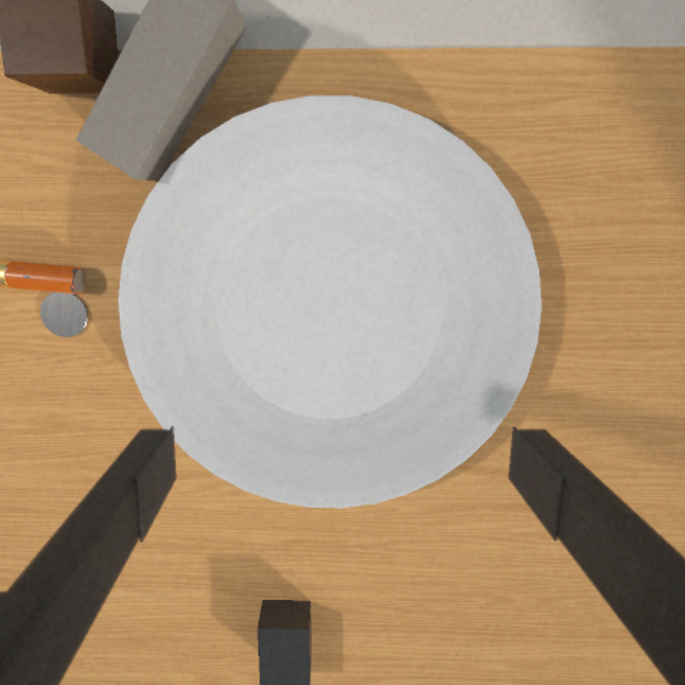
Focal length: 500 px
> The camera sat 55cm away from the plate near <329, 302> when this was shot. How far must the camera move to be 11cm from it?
44cm.
